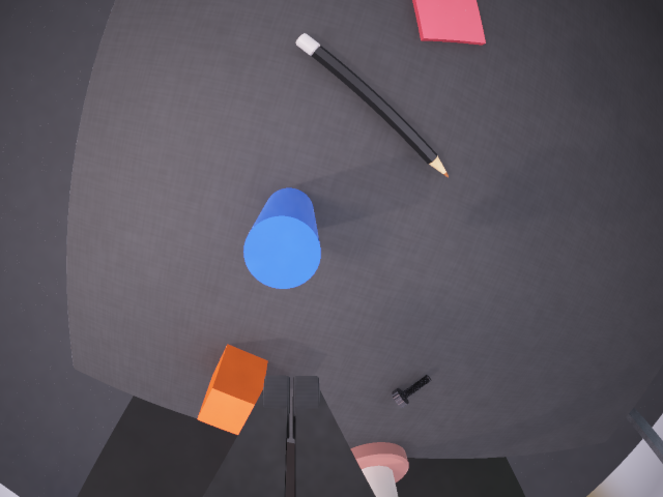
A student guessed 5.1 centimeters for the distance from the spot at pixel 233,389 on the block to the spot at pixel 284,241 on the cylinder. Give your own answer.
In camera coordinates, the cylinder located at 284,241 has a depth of 13.7 centimeters.
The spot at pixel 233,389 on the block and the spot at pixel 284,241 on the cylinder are 13.7 centimeters apart.
